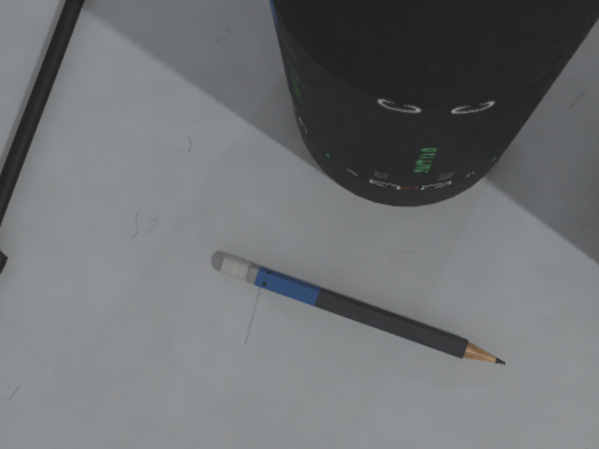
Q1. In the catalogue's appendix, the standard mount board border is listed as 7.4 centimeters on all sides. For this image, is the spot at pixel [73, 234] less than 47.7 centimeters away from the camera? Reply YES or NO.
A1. YES.

